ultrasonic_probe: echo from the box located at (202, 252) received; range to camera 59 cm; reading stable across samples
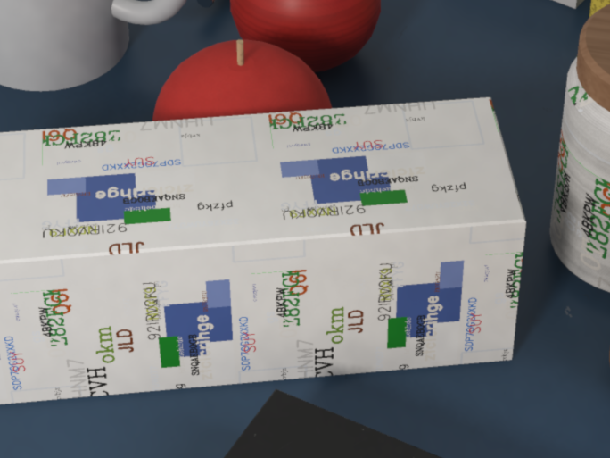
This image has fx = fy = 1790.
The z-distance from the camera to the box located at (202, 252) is 59 cm.
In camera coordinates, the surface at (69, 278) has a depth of 59.2 cm.
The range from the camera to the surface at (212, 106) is 65.7 cm.
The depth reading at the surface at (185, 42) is 78.1 cm.
